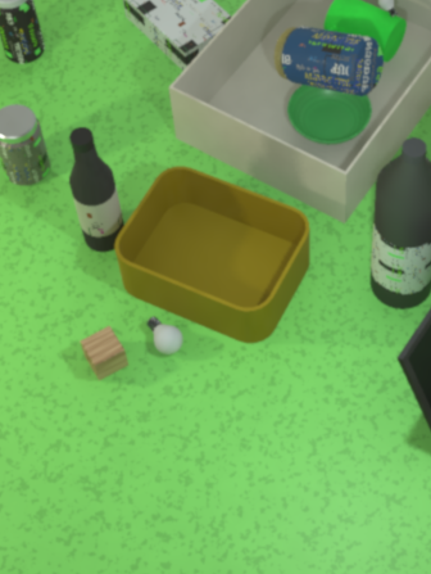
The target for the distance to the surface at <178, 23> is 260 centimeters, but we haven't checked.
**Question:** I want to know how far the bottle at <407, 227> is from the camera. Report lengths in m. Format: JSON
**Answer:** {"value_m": 1.6}

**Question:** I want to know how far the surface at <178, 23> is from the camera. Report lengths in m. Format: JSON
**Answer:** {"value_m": 2}

